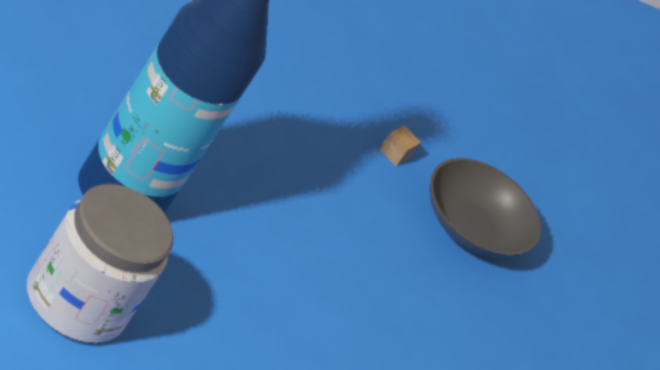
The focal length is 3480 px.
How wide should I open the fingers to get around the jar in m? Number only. 0.08
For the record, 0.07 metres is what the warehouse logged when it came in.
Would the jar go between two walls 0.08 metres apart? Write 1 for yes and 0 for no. 1
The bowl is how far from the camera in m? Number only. 2.55
